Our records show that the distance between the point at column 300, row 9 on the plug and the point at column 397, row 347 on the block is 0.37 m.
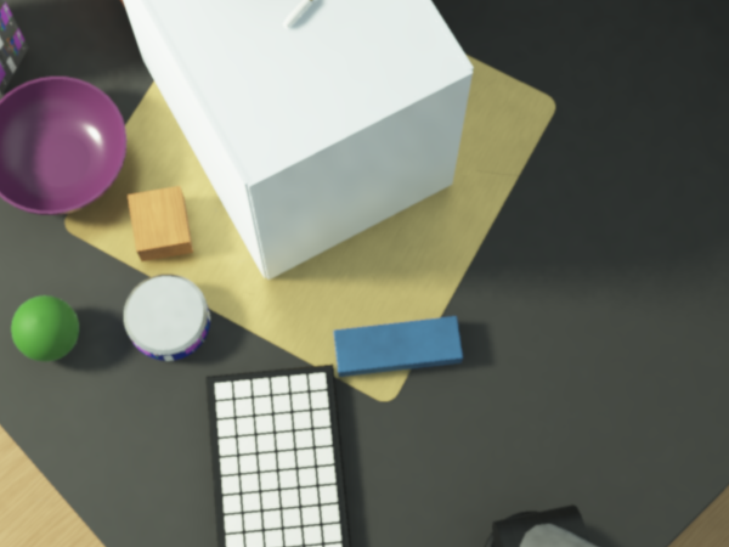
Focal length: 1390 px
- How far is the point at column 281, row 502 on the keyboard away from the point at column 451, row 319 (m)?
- 0.25 m
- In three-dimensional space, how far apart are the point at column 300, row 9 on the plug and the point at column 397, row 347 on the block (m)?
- 0.37 m
